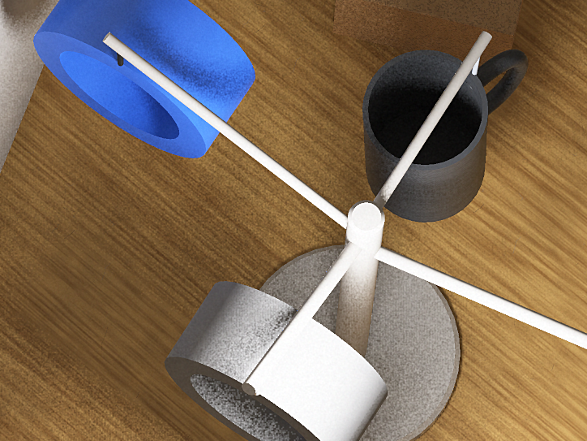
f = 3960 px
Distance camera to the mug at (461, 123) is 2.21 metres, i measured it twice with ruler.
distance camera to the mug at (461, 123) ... 2.21 metres
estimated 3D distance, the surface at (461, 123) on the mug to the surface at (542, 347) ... 0.16 metres
